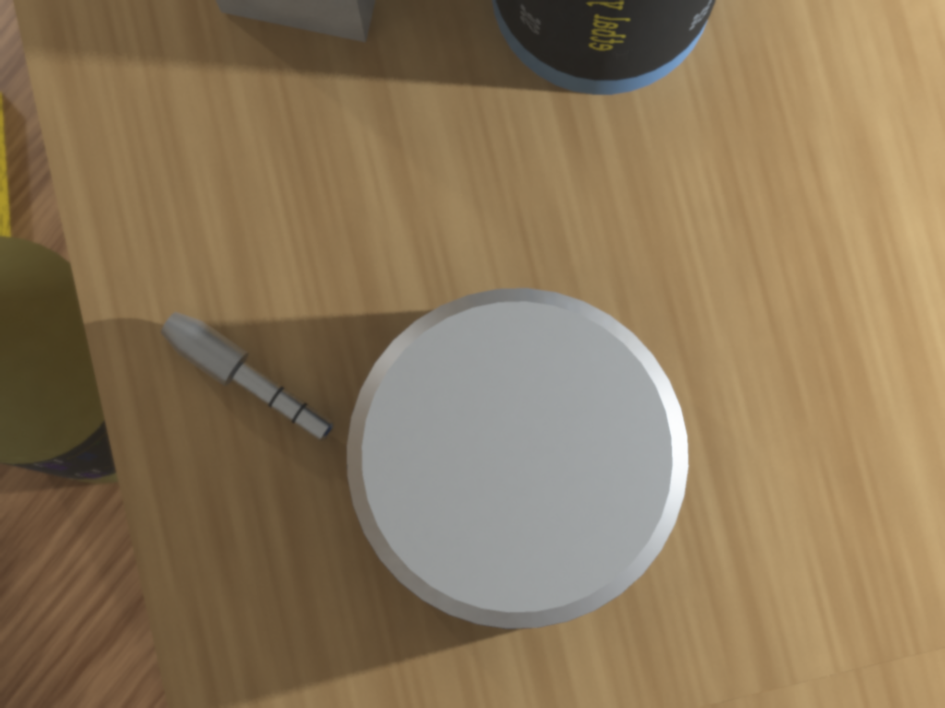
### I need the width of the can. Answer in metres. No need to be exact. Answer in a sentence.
I'd say 0.08 m.

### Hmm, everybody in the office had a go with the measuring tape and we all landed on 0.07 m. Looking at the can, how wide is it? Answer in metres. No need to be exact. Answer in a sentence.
The stated value is 0.07 m.

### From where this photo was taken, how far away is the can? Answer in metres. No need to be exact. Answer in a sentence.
It's 0.39 m away.

